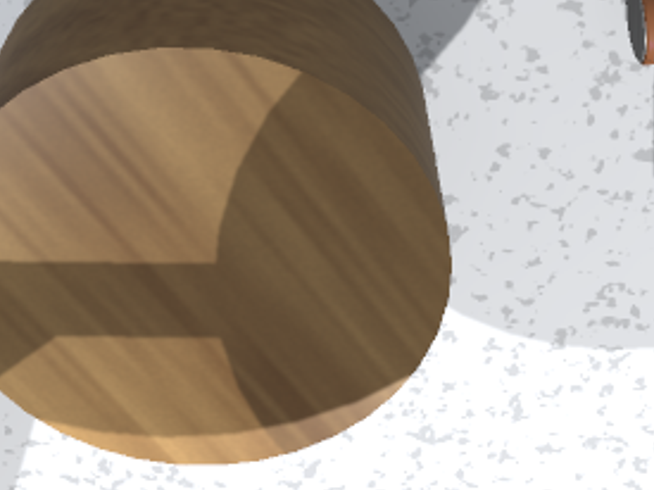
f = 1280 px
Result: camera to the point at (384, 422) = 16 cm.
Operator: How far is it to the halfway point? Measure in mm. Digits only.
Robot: 80
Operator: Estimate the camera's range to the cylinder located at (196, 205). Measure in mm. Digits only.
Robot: 110
